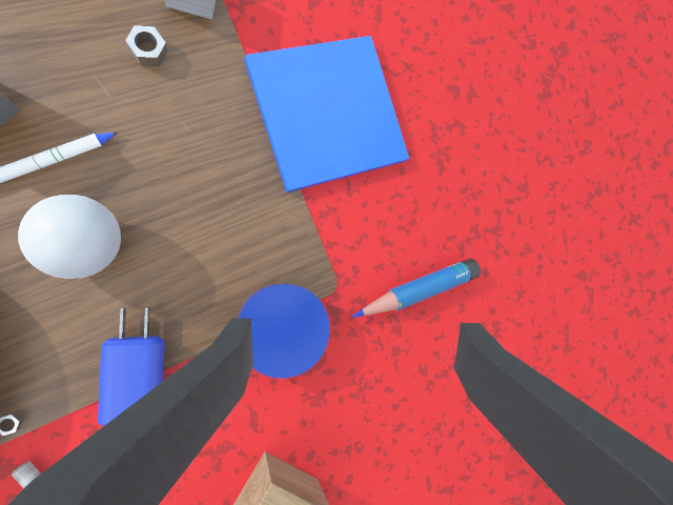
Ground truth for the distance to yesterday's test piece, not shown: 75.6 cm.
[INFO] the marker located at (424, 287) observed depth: 26.4 cm
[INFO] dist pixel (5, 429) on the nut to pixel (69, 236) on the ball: 11.6 cm
